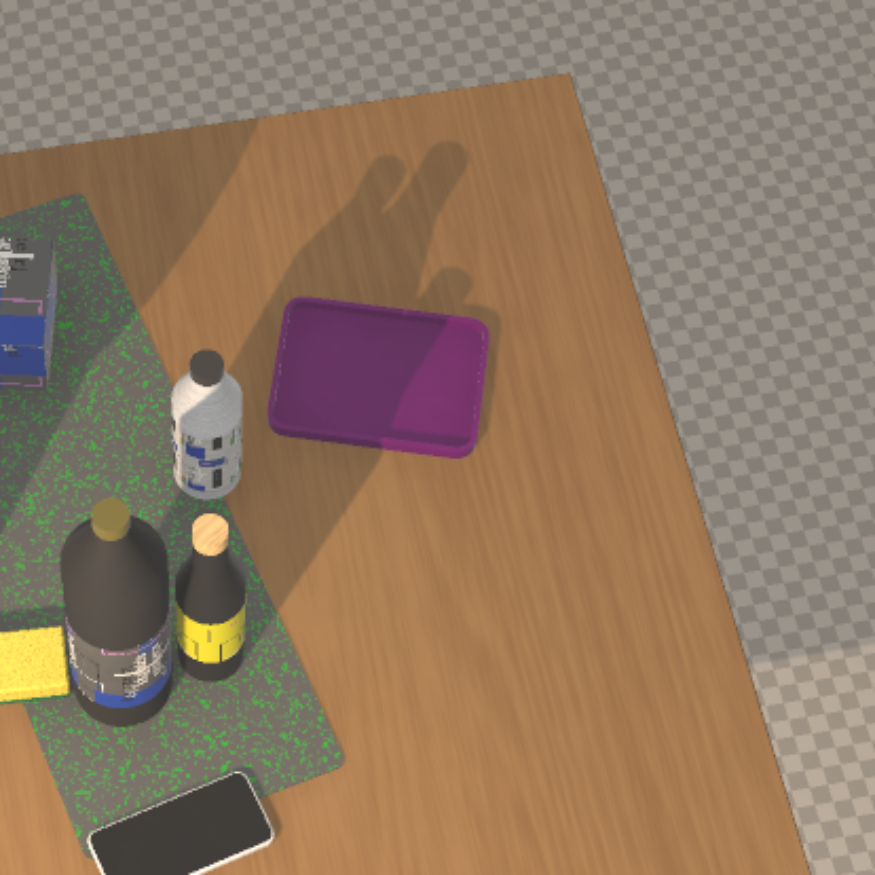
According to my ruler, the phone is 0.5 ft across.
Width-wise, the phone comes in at 0.5 ft.
